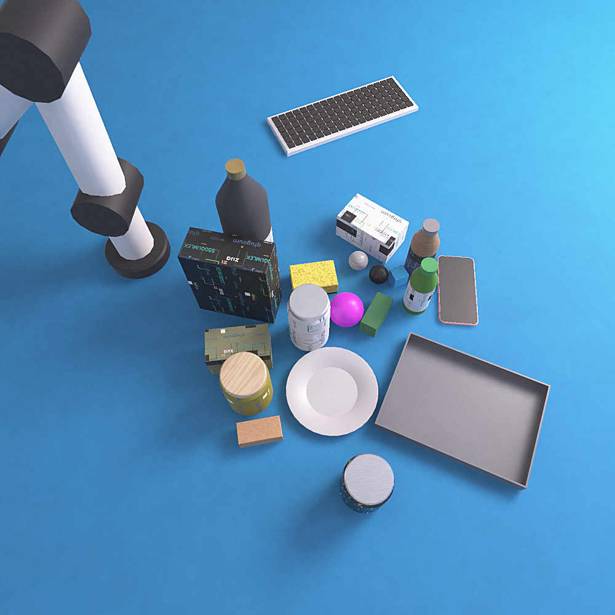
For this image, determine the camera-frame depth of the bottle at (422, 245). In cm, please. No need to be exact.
92 centimeters

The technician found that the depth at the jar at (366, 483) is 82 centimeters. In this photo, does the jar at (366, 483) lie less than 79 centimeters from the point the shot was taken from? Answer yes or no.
no

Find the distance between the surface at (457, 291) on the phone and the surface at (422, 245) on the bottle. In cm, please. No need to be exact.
16 centimeters

